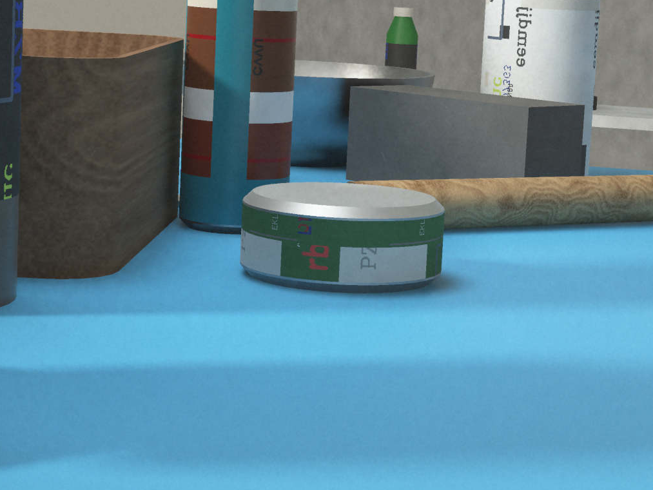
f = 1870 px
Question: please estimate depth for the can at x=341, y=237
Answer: Approximately 74.5 cm

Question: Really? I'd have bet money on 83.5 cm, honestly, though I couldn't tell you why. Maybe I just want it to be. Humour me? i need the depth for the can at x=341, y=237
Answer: Approximately 74.5 cm

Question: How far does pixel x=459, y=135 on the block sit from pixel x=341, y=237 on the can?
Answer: Approximately 32.9 cm

